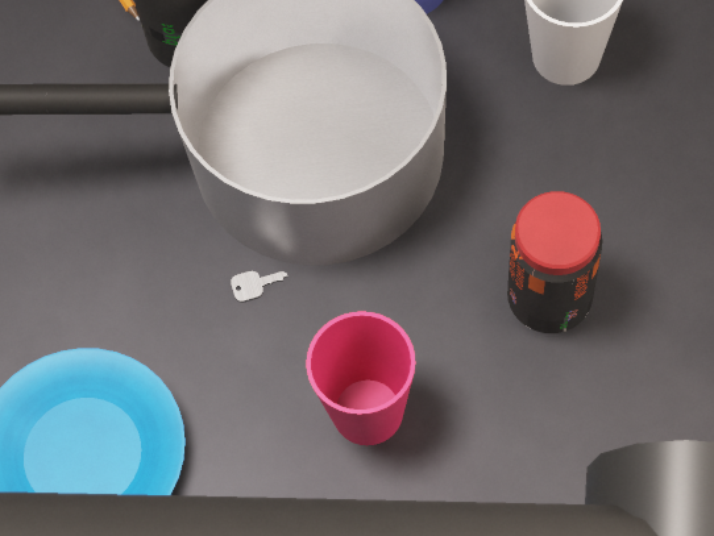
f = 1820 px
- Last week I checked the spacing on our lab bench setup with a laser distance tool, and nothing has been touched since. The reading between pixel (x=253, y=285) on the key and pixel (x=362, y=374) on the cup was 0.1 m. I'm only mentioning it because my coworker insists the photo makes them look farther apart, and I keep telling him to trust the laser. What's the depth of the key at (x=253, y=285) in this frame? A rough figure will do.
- Approx. 1.2 m.
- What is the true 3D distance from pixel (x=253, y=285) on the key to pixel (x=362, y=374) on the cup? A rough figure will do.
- 0.1 m.
